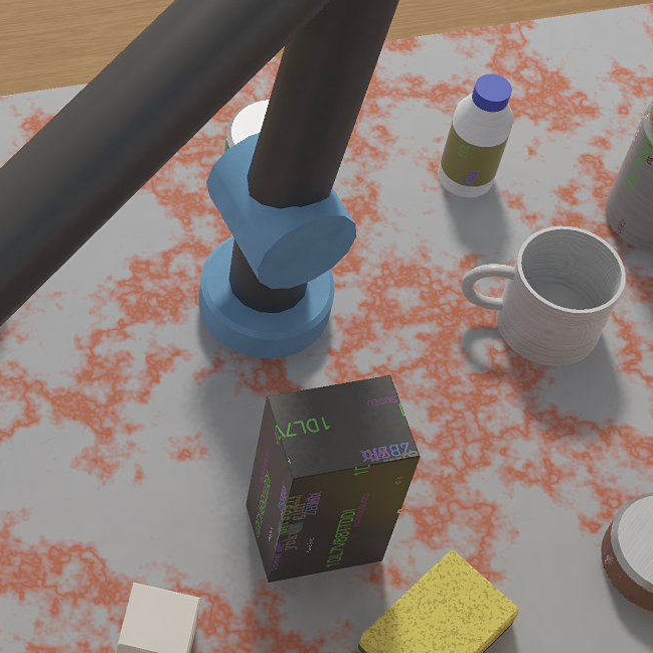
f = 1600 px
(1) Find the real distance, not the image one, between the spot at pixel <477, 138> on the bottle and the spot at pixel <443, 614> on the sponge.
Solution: 16 inches
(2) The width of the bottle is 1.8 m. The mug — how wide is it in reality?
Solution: 4.3 inches
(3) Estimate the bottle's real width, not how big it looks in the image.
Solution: 1.8 m can't be right. It looks like about 1.8 inches.
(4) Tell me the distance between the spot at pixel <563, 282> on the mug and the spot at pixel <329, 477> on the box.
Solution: 14.9 inches
